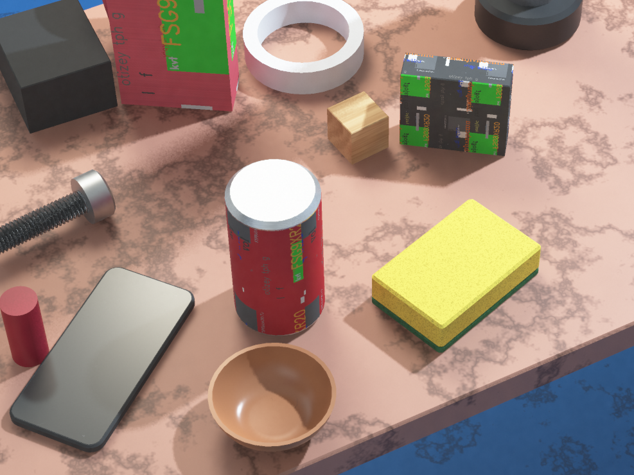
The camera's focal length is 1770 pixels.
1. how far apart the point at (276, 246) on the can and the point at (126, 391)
151mm.
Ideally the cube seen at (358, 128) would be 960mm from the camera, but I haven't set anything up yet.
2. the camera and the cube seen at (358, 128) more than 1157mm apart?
Yes.
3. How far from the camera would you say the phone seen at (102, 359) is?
1253mm.
